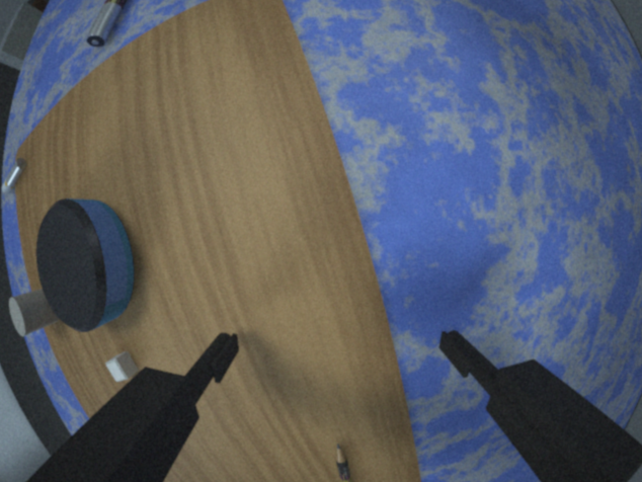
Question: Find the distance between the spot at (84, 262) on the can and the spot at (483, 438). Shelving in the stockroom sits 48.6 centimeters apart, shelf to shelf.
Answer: 31.4 centimeters

